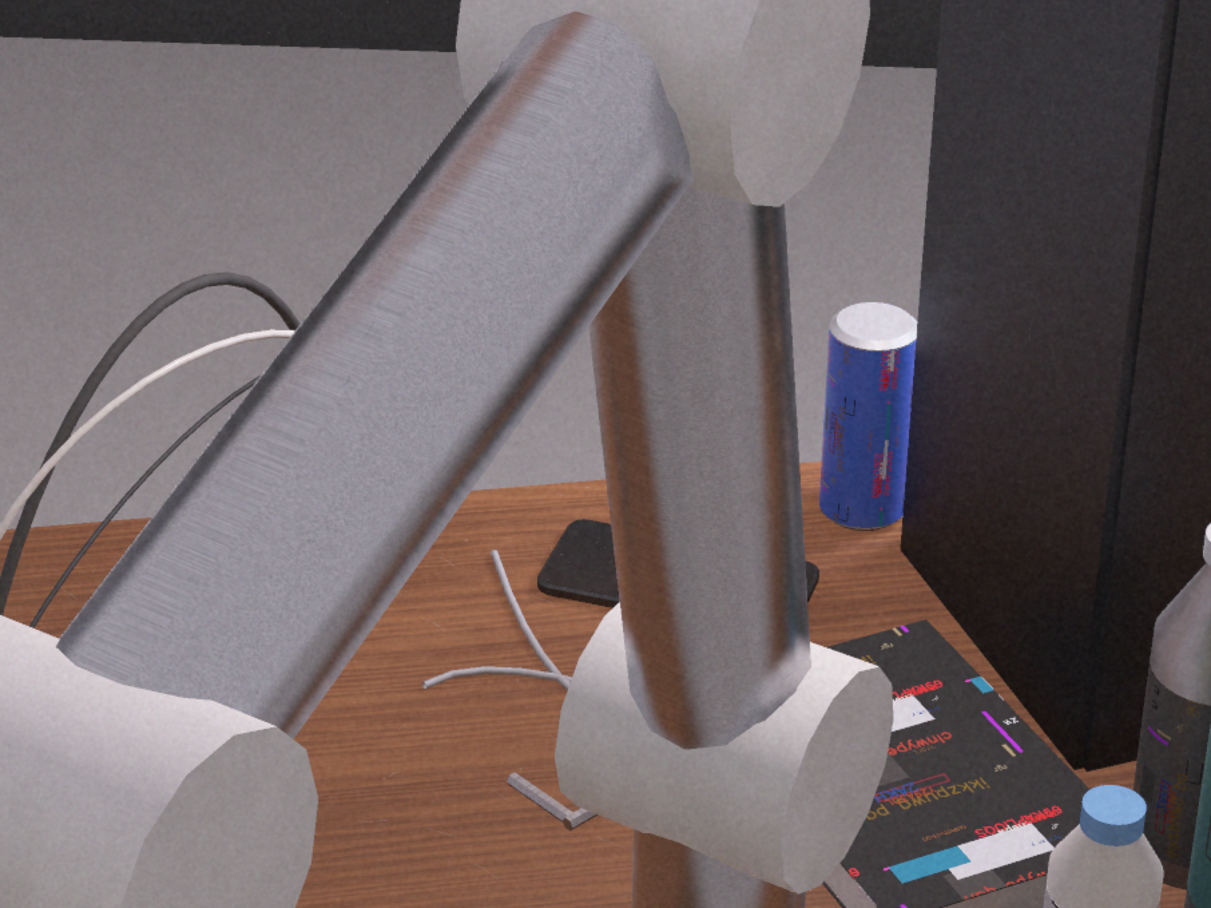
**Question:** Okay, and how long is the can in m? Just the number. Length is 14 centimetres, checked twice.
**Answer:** 0.14

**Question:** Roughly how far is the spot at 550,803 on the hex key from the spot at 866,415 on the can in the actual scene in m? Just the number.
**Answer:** 0.33

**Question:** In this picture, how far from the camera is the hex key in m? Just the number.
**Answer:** 1.69

